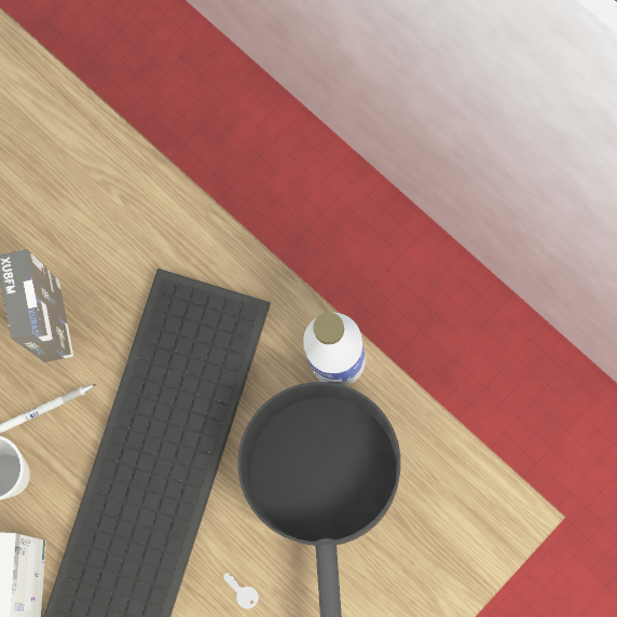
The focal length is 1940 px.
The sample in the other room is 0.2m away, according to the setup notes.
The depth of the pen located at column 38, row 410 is 2.1m.
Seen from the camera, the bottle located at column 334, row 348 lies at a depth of 1.9m.
